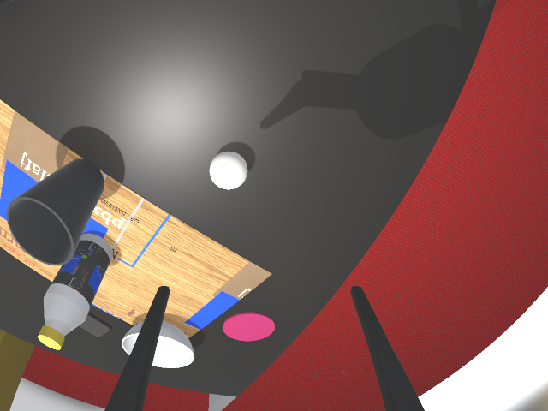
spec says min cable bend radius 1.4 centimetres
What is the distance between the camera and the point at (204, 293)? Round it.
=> 41 centimetres
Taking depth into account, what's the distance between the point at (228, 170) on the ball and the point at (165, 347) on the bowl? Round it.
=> 41 centimetres
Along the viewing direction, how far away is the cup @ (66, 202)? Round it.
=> 21 centimetres
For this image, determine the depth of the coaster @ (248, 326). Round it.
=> 47 centimetres
